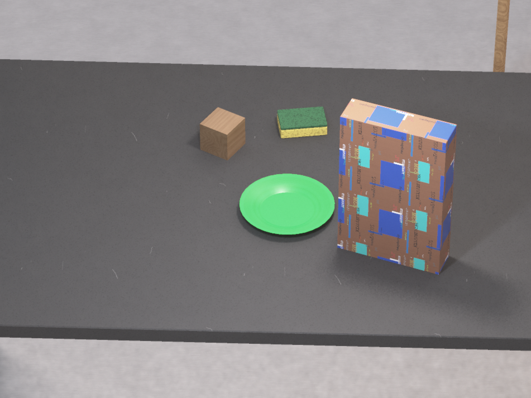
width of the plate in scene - 17 centimetres
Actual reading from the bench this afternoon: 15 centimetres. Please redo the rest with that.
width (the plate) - 15 centimetres
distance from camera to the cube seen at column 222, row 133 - 388 centimetres
